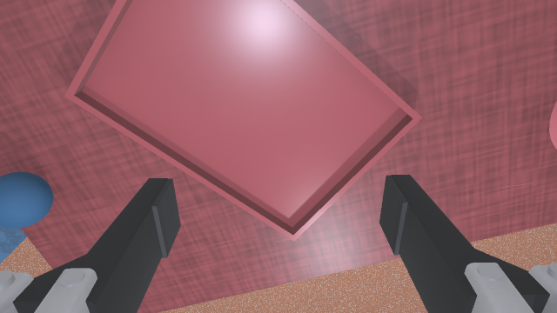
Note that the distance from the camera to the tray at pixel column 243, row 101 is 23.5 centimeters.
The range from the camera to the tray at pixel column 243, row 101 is 23.5 centimeters.
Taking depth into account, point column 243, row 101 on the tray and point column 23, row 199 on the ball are 16.8 centimeters apart.
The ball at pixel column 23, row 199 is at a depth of 23.1 centimeters.
